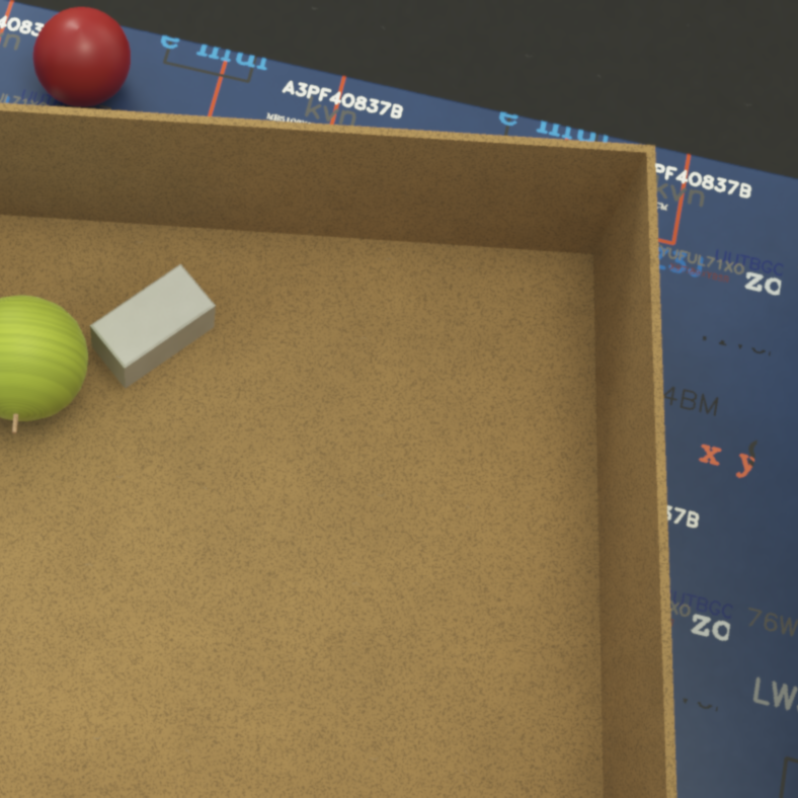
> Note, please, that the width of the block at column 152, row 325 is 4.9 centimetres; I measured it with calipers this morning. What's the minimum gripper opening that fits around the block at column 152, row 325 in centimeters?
4.9 centimetres.
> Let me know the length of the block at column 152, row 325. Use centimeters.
8.3 centimetres.
